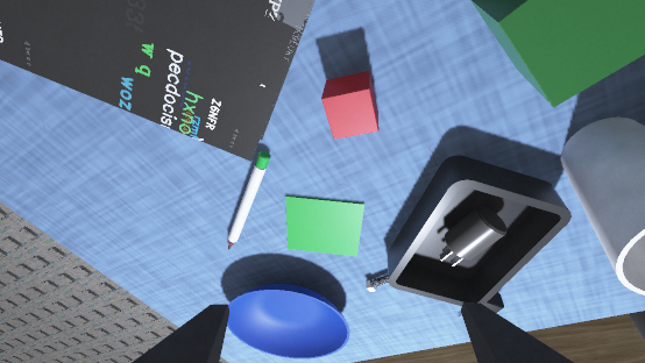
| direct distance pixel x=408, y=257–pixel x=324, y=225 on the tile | 8 centimeters |
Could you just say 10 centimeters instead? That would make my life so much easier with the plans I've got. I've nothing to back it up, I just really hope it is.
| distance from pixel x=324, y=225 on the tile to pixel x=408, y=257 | 8 centimeters |
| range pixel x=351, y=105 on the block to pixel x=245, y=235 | 20 centimeters |
